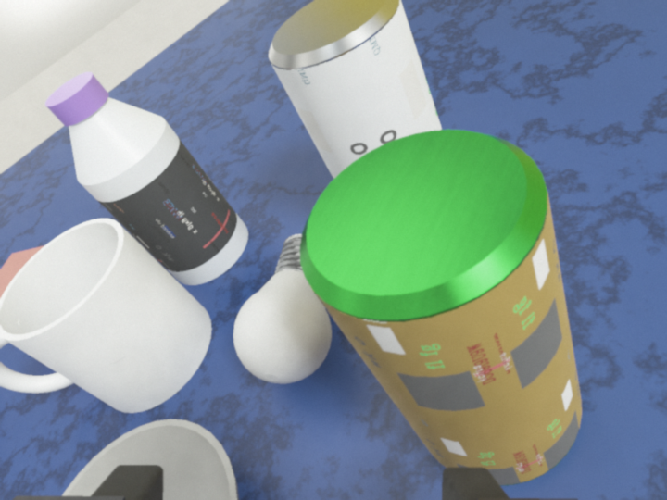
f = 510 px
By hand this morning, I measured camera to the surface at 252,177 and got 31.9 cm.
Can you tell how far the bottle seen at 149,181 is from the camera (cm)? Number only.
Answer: 22.6
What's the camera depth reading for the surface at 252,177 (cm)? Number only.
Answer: 31.9
